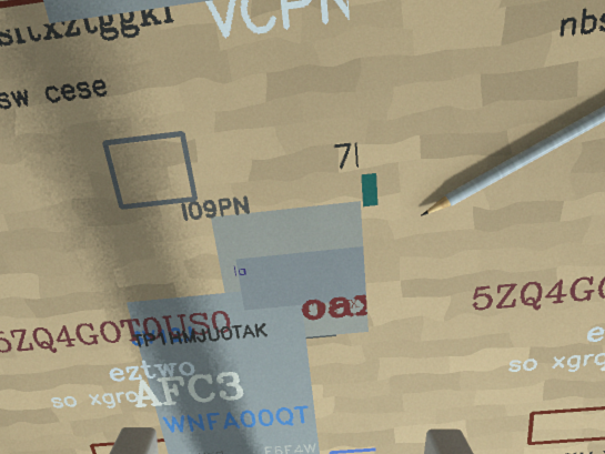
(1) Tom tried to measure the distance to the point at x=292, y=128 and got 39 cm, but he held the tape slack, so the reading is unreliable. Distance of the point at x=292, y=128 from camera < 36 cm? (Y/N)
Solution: Y
